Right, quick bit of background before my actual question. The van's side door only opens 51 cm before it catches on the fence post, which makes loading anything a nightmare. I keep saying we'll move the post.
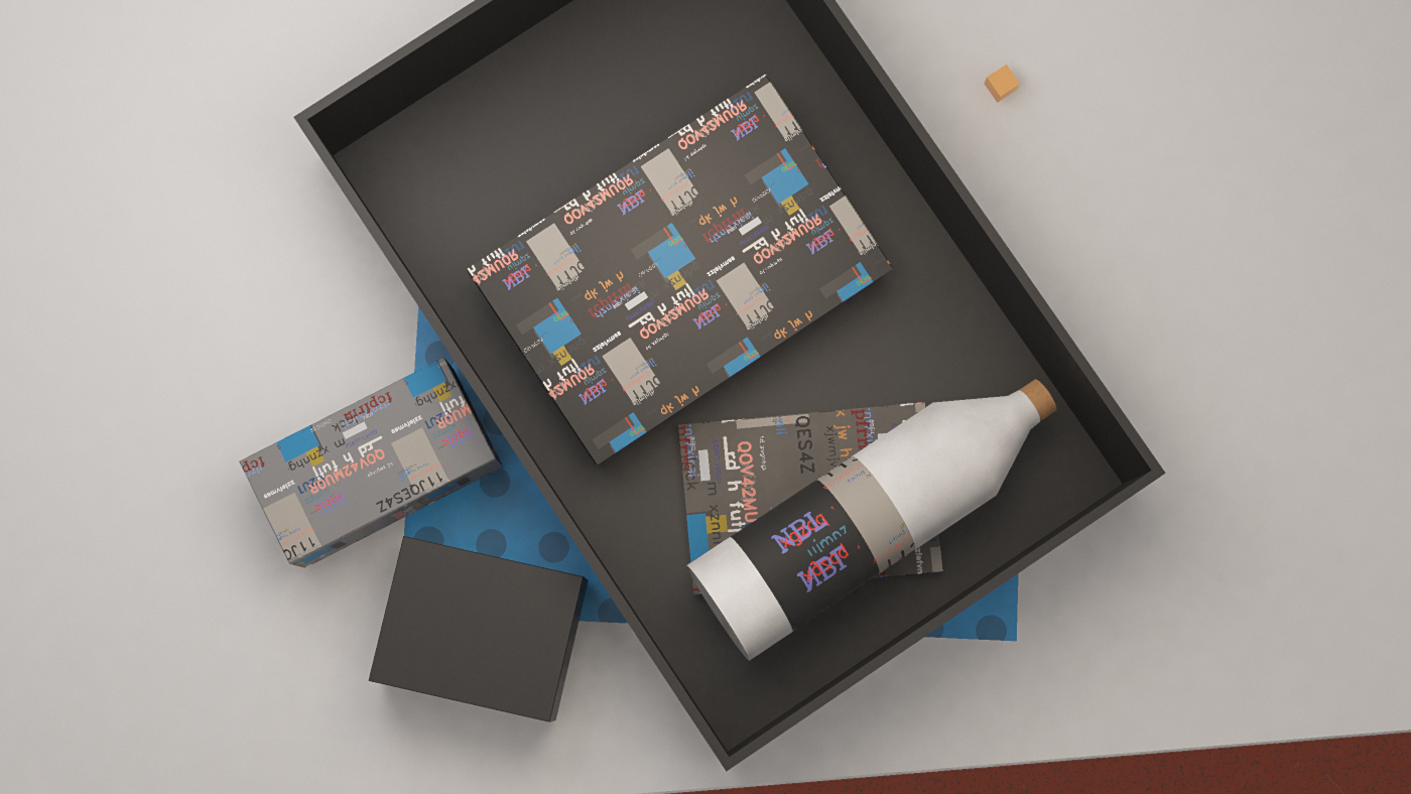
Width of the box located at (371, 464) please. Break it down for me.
Depth ≈ 169.2 cm
Opposite edges: (342, 409), (398, 520)
Span in pixels = √((398 − 342)² + (520 − 409)²) = 124 px
Focal length ≈ 2160 px
True span = depth × span in pixels / focal length = 169.2 × 124 / 2160 = 9.7 cm
